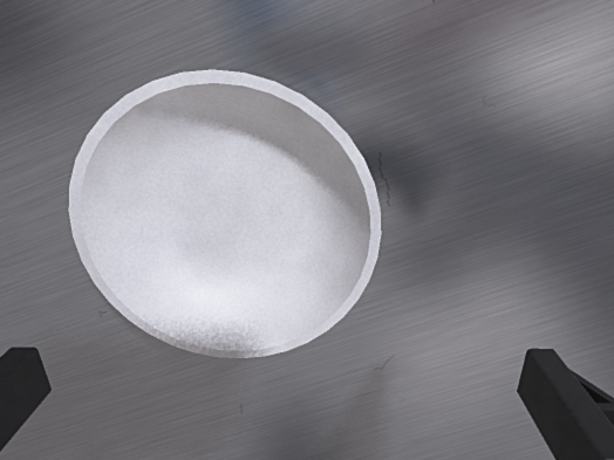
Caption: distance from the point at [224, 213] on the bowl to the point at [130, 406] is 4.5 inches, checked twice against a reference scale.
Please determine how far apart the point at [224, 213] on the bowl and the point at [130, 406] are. I get 4.5 inches.
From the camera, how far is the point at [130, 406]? 8 inches.
